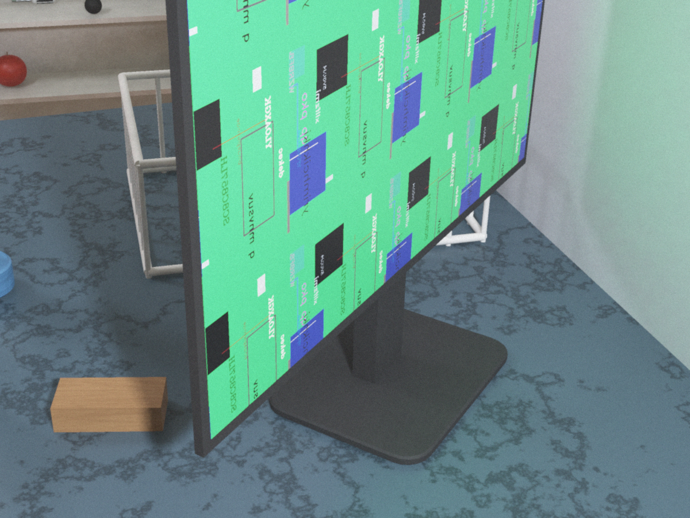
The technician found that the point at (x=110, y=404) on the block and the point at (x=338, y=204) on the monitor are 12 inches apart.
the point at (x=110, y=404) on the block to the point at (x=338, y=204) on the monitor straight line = 12 inches
